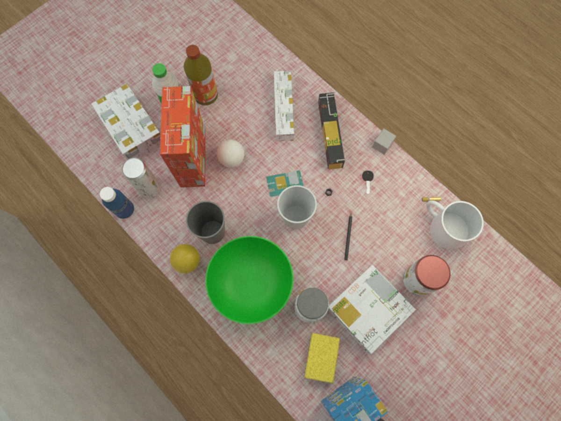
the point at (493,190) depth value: 1947 millimetres
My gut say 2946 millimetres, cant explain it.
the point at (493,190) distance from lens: 1947 millimetres
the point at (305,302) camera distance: 969 millimetres
